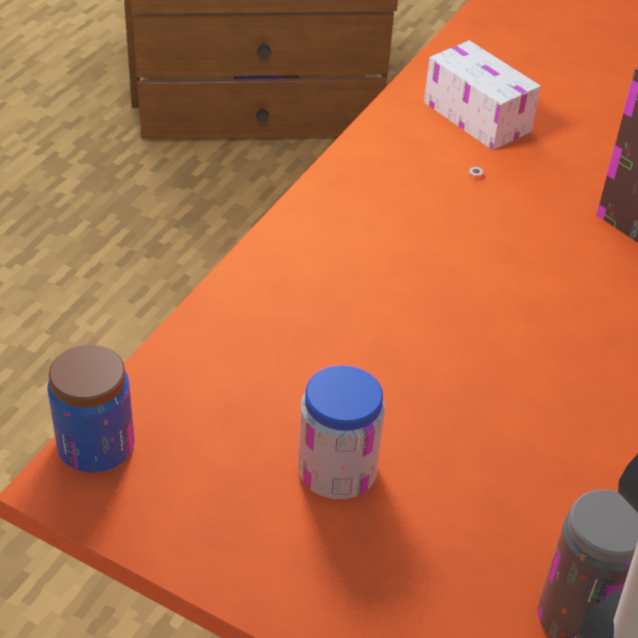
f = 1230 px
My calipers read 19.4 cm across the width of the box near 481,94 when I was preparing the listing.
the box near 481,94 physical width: 19.4 cm
